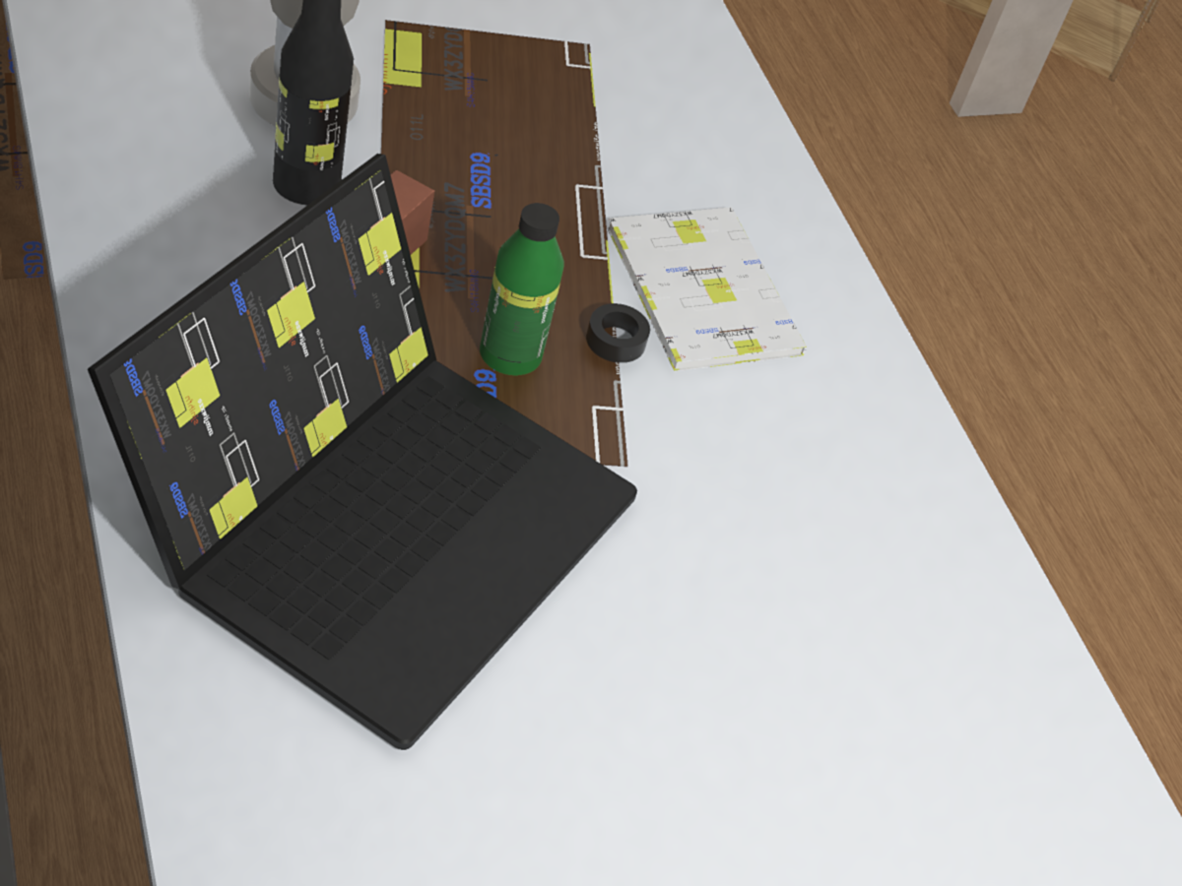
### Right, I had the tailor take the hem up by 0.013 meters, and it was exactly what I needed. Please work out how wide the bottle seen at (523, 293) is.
0.05 meters.

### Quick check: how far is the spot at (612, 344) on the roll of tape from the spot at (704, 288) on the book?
0.13 meters.

